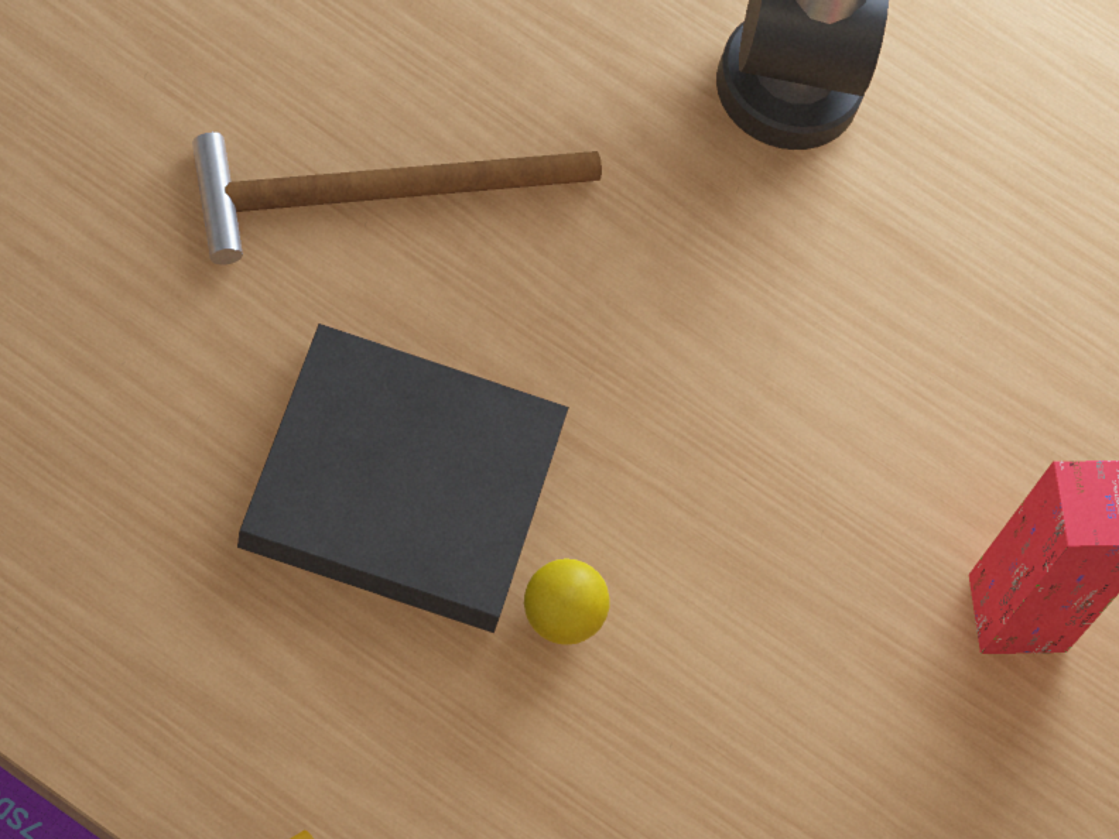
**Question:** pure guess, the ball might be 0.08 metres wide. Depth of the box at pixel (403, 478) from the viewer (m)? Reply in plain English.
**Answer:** That's 2.16 metres.

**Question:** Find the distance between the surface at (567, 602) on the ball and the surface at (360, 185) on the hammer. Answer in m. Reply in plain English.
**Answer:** Estimated: 0.41 metres.

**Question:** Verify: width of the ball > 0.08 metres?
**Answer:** Nope

